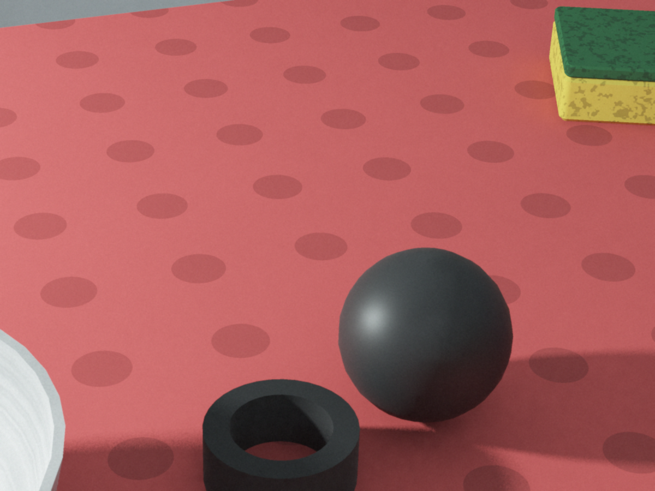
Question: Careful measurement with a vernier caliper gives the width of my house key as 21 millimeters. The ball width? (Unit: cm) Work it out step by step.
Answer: Depth ≈ 46.0 cm
Endpoints: (339, 329), (512, 340)
Size in the image = √((512 - 339)² + (340 - 329)²) = 173 px
Focal length ≈ 1450 px
True size = depth · size in the image / focal length = 46.0 · 173 / 1450 = 5.5 cm
